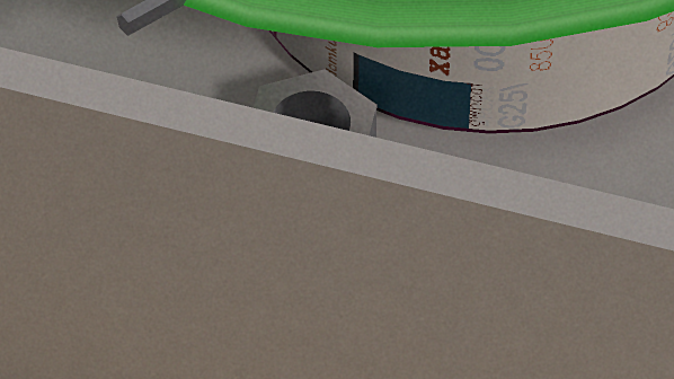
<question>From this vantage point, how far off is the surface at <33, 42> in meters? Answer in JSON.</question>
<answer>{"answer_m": 0.534}</answer>
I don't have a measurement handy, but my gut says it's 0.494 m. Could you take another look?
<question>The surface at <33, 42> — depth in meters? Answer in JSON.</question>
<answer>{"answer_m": 0.534}</answer>
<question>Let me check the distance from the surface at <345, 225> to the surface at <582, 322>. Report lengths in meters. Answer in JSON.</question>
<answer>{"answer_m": 0.035}</answer>
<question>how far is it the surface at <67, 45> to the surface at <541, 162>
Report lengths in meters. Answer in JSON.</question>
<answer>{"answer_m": 0.082}</answer>
